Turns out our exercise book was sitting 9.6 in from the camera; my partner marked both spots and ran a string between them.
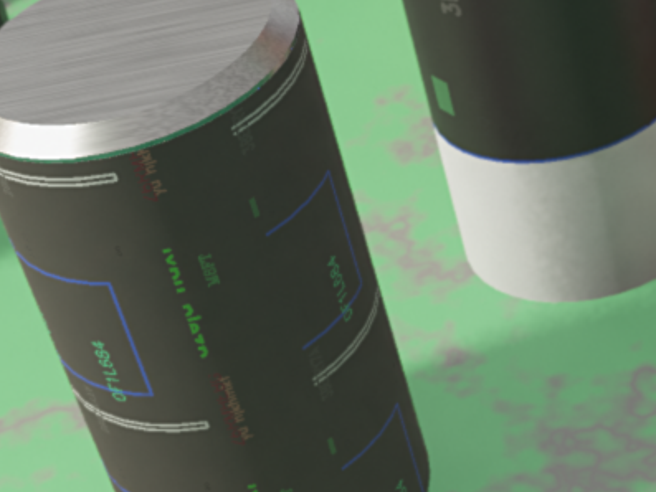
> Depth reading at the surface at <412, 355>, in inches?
18.9 in
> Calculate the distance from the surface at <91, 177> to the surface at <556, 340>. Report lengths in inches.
6 in
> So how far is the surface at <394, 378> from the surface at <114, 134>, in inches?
3.6 in
